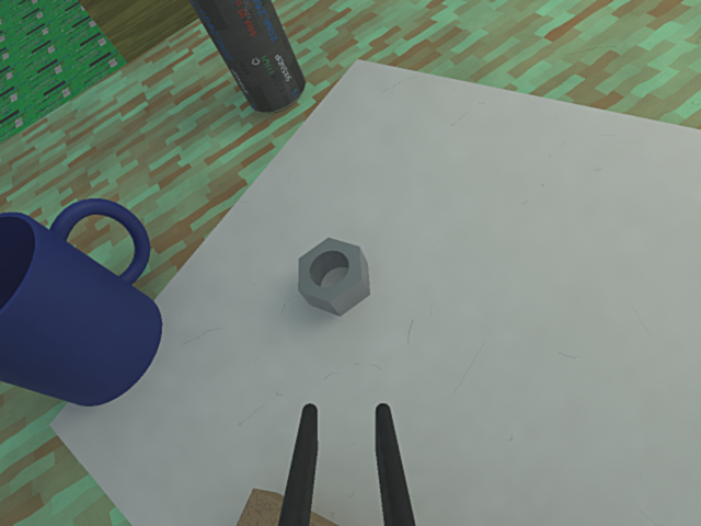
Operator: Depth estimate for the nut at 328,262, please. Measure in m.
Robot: 0.283 m or so.
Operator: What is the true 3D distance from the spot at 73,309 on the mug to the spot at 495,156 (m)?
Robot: Approximately 0.265 m.
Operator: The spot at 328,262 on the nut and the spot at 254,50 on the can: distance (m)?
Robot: Around 0.174 m.
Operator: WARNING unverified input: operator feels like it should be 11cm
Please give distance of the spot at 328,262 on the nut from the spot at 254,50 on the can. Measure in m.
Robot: 0.174 m
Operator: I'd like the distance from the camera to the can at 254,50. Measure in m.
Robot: I'd say 0.336 m.
